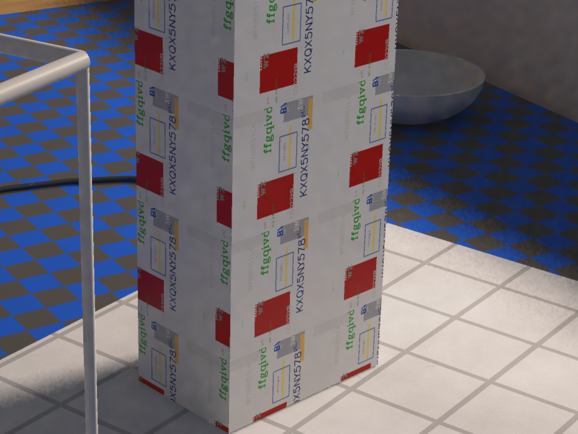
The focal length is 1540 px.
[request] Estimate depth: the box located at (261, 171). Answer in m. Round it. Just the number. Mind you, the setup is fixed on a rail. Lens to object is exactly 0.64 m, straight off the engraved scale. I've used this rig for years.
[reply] 0.64
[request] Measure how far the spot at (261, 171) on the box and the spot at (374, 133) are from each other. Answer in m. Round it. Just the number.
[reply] 0.07
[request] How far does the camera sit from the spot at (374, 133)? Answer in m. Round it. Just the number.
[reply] 0.68
